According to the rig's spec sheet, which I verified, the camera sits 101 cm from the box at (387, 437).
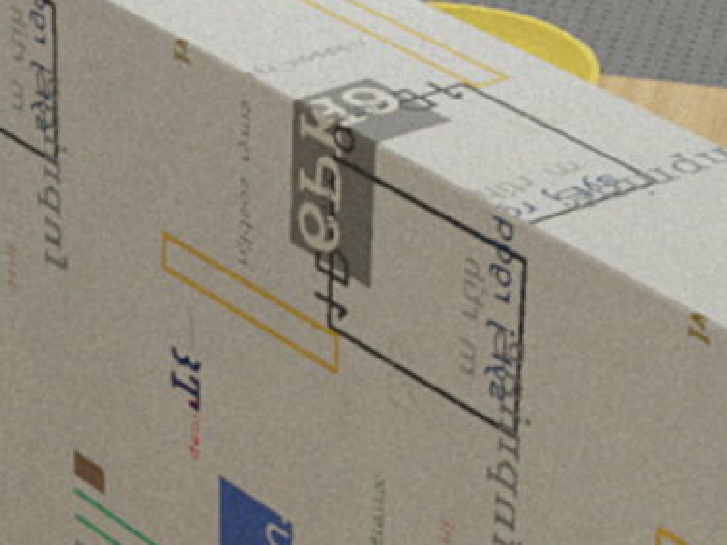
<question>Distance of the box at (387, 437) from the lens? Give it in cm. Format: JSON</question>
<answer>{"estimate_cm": 101}</answer>
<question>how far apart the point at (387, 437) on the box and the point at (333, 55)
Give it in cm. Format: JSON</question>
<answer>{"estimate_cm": 11.2}</answer>
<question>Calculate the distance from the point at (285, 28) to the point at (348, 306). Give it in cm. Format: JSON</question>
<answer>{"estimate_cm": 9.3}</answer>
